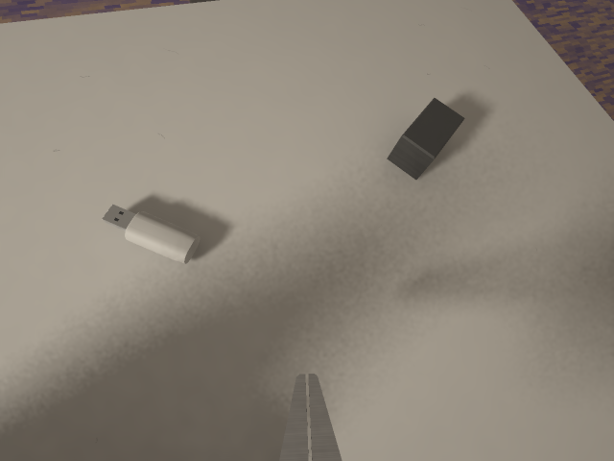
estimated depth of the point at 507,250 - 7.4in
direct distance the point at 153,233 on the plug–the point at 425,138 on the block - 5.5in
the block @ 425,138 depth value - 7.1in
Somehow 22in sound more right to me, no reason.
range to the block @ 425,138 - 7.1in
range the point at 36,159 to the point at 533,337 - 10.1in
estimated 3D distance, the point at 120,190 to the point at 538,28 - 90.1in
